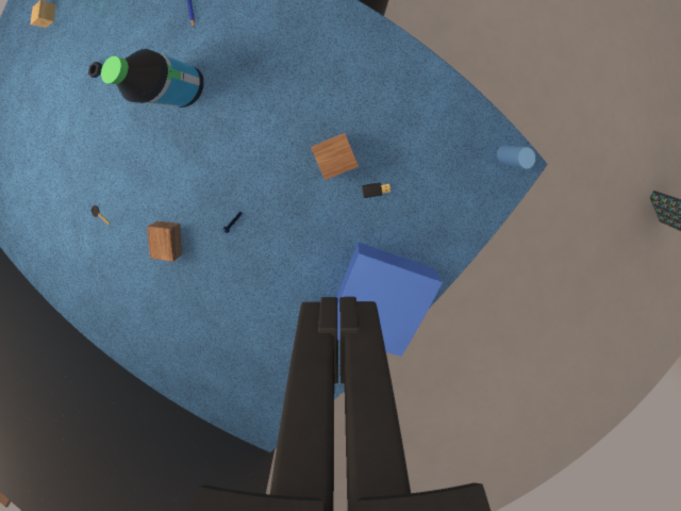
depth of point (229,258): 46.9 cm
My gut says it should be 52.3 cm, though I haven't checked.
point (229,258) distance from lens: 46.9 cm
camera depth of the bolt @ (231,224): 44 cm
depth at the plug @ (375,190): 41.8 cm
